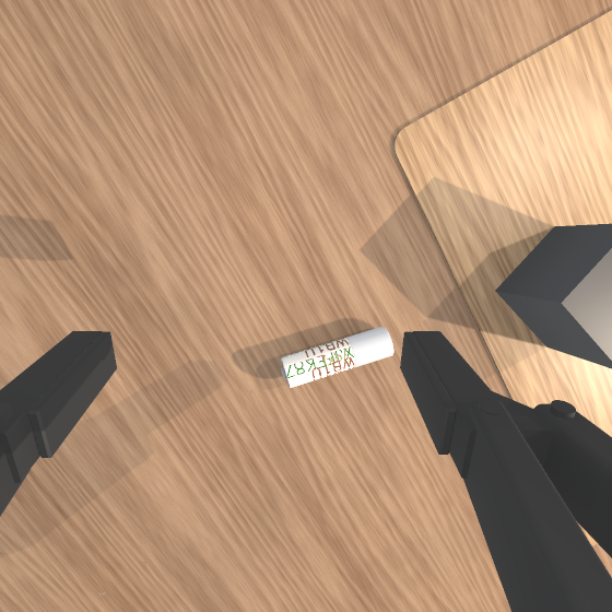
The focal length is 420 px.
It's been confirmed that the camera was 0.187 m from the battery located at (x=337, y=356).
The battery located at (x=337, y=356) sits 0.187 m from the camera.
